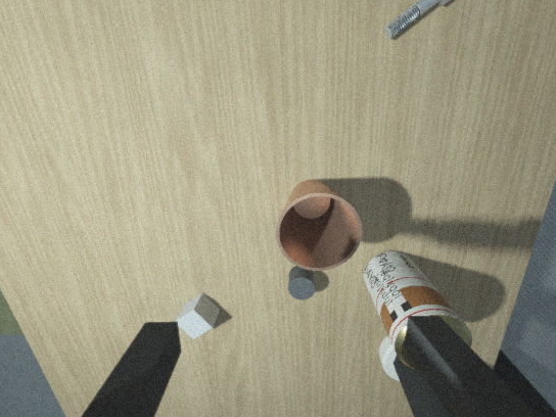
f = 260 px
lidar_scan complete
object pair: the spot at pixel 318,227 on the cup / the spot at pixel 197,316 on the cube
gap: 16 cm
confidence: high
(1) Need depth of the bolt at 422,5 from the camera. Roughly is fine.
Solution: 19 cm
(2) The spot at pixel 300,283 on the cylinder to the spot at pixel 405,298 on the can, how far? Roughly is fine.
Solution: 9 cm
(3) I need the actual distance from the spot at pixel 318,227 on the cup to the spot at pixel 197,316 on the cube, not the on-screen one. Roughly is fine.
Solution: 16 cm
